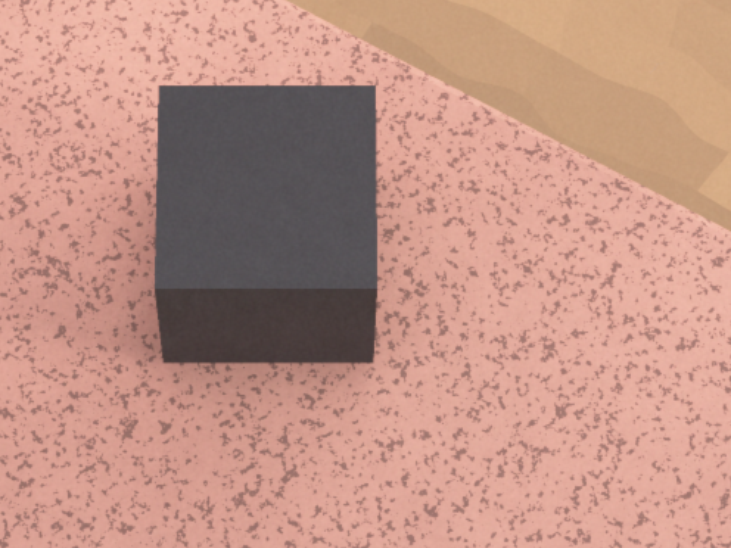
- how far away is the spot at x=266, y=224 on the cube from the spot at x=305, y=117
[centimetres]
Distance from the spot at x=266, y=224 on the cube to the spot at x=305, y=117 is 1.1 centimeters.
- 1.1 centimeters.
